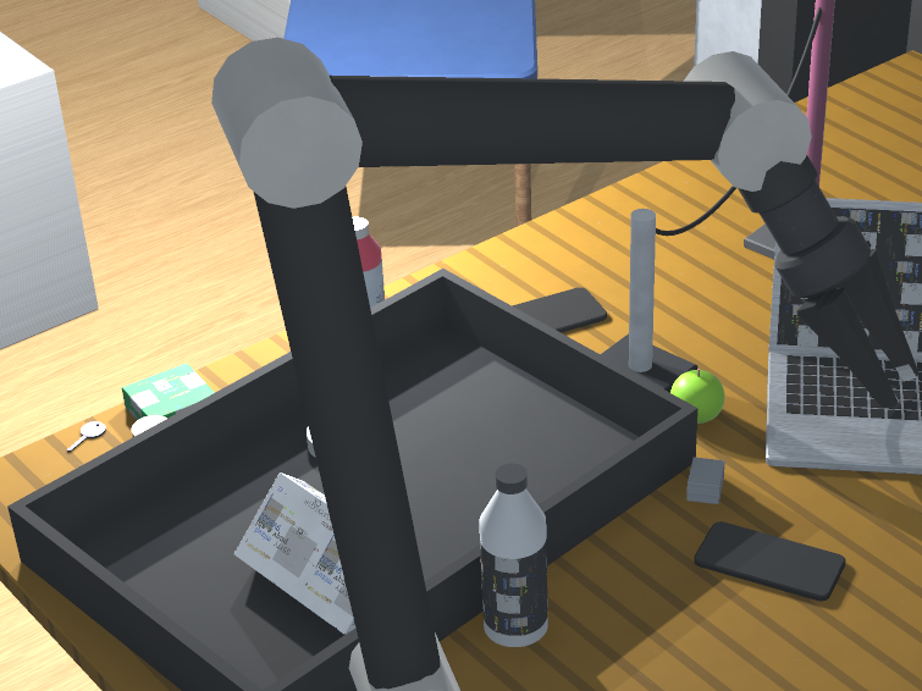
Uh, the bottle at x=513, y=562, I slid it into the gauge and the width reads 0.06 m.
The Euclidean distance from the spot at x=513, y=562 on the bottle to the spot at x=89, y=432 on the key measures 0.59 m.
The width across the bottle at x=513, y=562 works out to 0.06 m.
